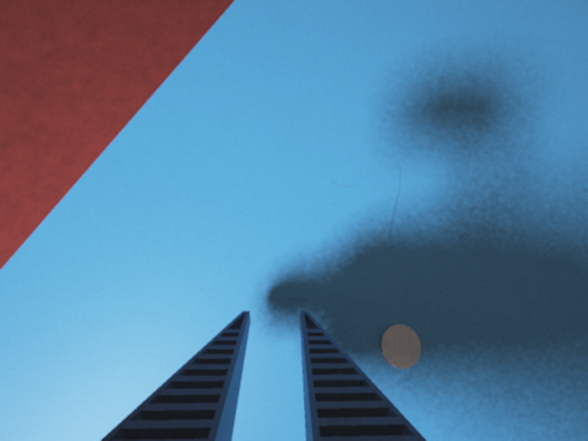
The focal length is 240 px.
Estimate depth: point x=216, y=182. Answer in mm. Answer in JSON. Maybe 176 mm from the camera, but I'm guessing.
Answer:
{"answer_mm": 135}
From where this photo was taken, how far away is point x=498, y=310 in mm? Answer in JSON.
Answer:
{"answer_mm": 128}
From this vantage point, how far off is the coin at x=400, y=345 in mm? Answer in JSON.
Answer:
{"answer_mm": 119}
